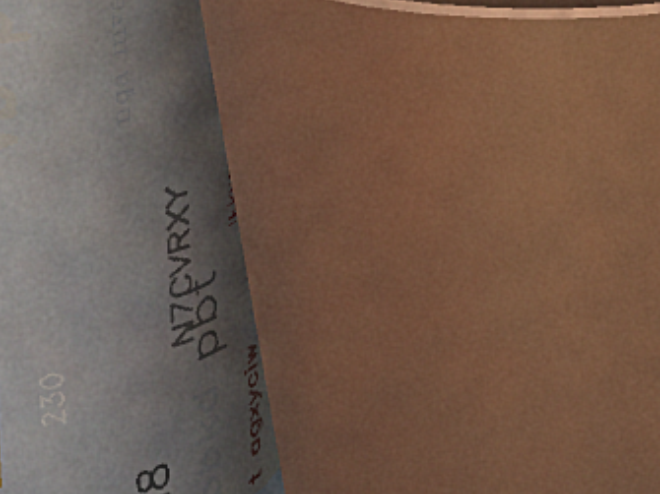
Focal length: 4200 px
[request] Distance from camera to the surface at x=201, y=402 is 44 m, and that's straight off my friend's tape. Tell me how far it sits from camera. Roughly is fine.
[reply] It looks closer to 44 cm, so I'd double-check that 44 m.
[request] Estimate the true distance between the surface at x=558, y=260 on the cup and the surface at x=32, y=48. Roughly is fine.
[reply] 6 cm.
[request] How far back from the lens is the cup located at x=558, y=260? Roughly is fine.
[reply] 39 cm.
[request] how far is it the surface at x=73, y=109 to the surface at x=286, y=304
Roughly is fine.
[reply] 3 cm.
